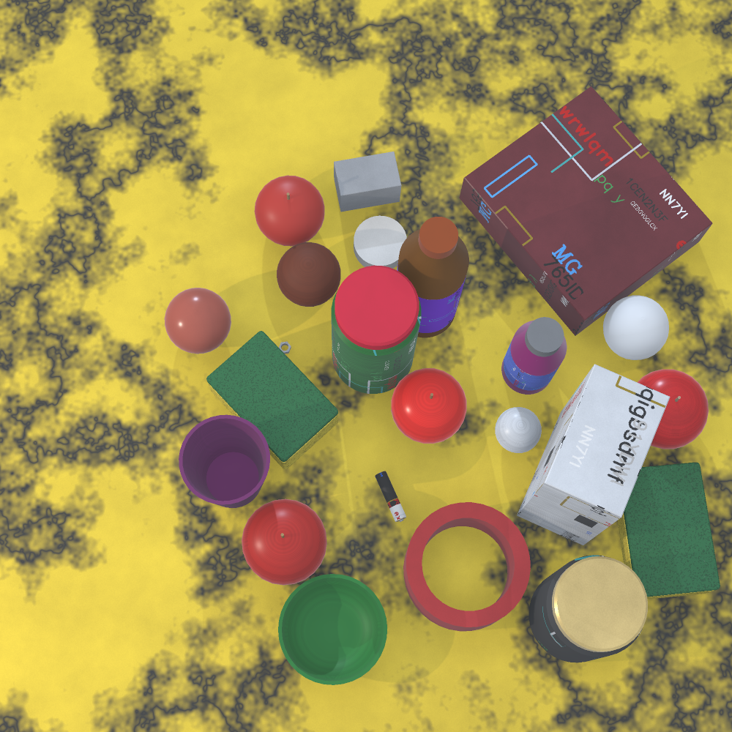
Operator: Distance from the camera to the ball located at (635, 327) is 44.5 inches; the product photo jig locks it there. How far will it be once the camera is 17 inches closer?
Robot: 27.5 inches.
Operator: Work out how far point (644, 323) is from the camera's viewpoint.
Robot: 44.5 inches.
